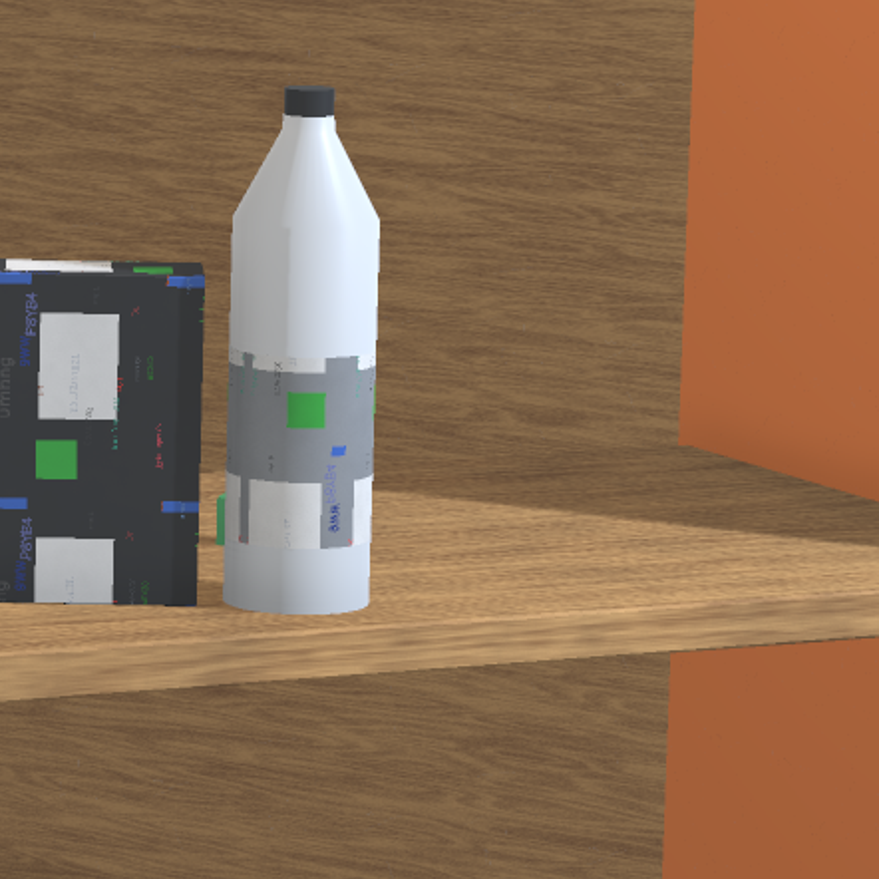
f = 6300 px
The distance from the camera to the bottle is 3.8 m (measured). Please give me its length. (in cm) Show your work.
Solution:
Distance ≈ 380.0 cm (as stated)
Opposite edges: (295, 614), (309, 87)
Span in the image = √((309 - 295)² + (614 - 87)²) = 527 px
Actual span = distance · span in the image / focal length = 380.0 · 527 / 6300 = 31.8 cm
